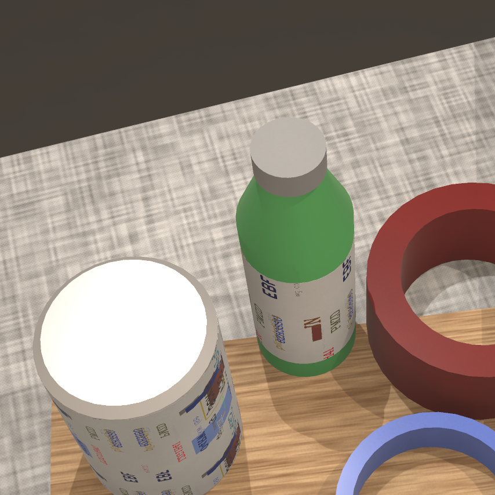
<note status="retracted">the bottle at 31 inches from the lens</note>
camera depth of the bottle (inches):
18
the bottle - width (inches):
2
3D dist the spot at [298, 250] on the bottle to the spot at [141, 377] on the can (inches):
3
